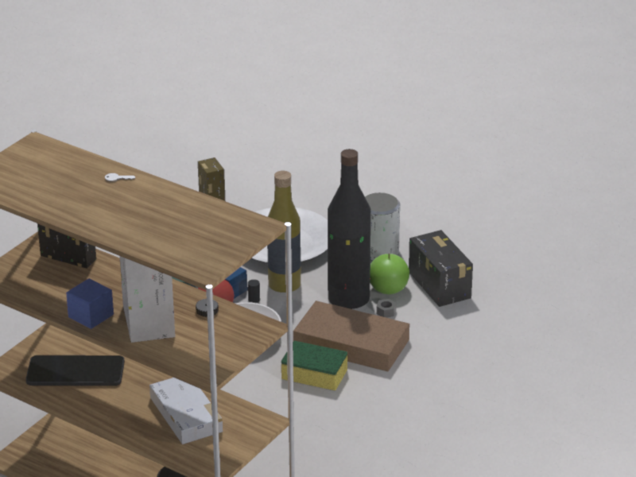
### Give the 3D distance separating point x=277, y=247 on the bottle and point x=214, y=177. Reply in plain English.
Estimated: 0.18 m.

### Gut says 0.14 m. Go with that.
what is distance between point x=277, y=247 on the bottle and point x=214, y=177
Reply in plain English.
The distance is about 0.18 m.

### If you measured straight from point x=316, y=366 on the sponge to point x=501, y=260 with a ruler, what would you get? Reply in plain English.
Approximately 0.51 m.

